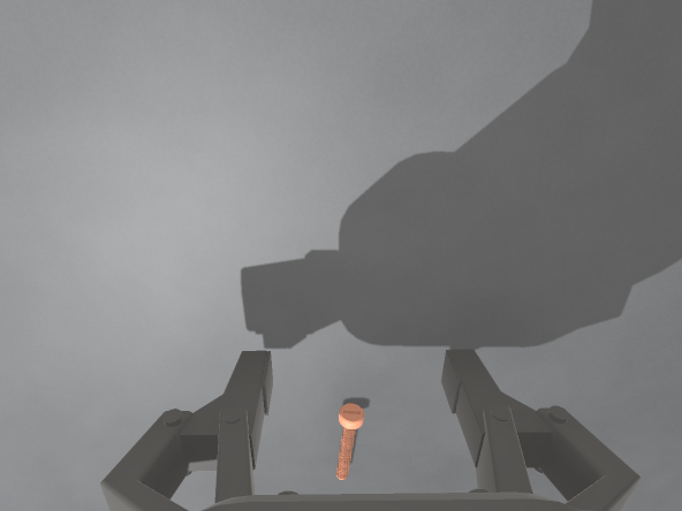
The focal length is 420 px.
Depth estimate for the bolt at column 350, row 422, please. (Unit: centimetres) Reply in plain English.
I'd say 15.3 cm.

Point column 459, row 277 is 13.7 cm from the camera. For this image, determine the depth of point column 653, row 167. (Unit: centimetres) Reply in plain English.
The camera is 12 cm from point column 653, row 167.

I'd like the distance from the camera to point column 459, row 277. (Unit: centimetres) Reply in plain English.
The camera is 13.7 cm from point column 459, row 277.

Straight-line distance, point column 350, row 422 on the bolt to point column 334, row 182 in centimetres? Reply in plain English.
It comes to 9 cm.

